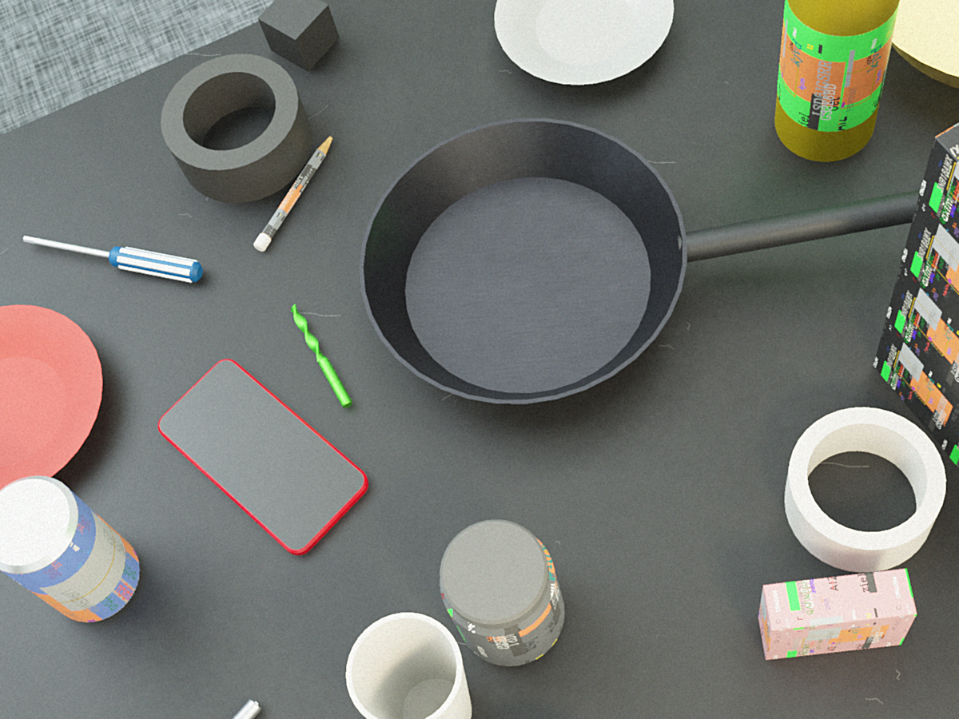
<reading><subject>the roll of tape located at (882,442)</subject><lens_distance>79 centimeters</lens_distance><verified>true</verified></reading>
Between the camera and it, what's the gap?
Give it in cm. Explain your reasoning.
Distance from the camera = 79.0 cm (your figure)
No estimate is needed, so the answer is 79.0 cm.
